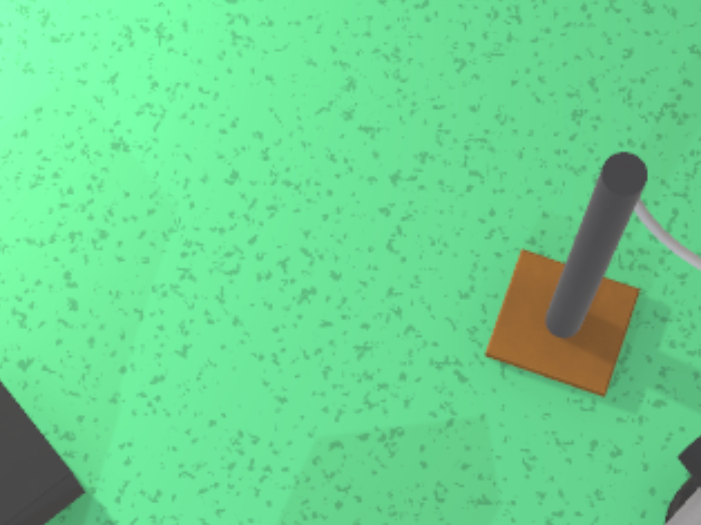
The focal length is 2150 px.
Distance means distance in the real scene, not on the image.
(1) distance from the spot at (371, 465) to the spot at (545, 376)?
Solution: Measured point to point, the spot at (371, 465) and the spot at (545, 376) are 0.16 metres apart.
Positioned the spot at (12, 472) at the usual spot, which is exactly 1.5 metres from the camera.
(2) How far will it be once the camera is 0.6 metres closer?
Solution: That comes to 0.9 metres.
